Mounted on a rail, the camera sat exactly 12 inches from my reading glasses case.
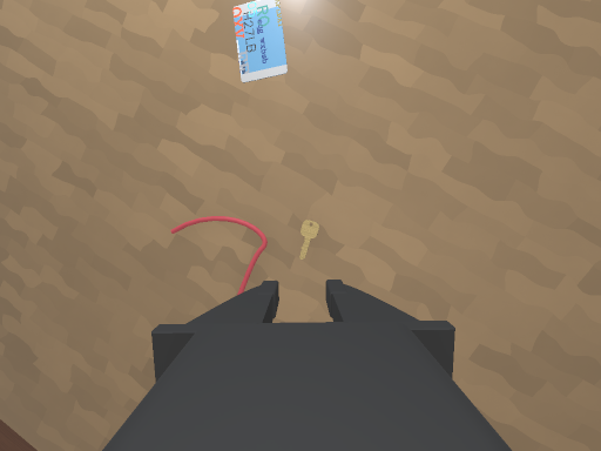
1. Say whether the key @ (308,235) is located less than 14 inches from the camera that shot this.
yep
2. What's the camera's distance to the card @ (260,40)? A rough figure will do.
approx. 11 inches
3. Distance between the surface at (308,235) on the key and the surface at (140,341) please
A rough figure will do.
approx. 10 inches
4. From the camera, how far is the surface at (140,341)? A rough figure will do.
approx. 12 inches
